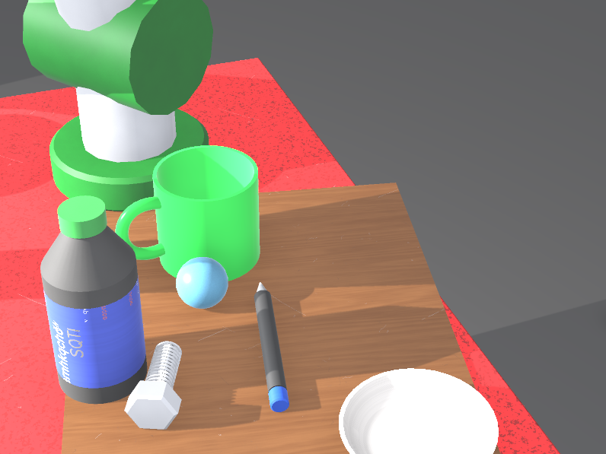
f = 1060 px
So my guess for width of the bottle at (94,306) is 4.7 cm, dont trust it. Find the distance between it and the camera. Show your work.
Physical span: about 6.0 cm
Edge pixels: (47, 306), (139, 292)
Span in the image = sqrt((139 - 47)^2 + (306 - 292)^2) = 93 px
Depth = focal length * physical span / span in the image = 1060 * 6.0 / 93 = 68.4 cm
